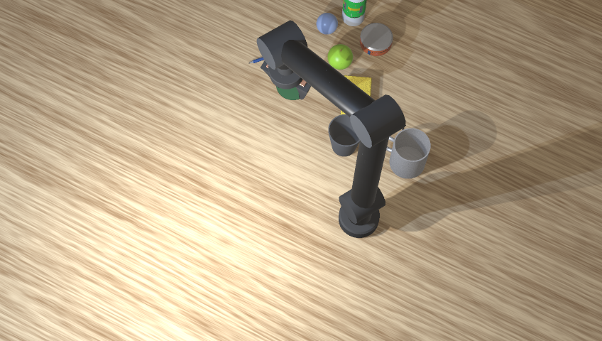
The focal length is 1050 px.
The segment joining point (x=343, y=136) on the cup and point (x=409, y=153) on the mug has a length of 0.17 m.
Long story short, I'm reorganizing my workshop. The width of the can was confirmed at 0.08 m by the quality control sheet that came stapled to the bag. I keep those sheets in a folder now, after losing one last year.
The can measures 0.08 m across.
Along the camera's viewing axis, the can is 2.63 m out.
